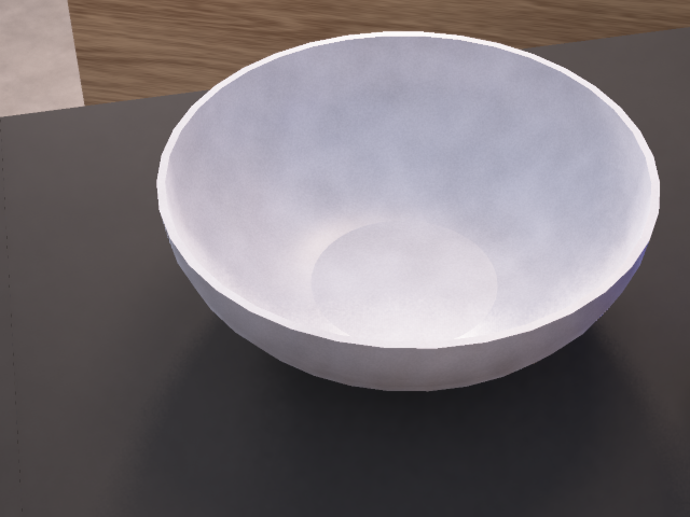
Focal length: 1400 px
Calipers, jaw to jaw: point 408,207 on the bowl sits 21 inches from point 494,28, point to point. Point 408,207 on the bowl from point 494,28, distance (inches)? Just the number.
21
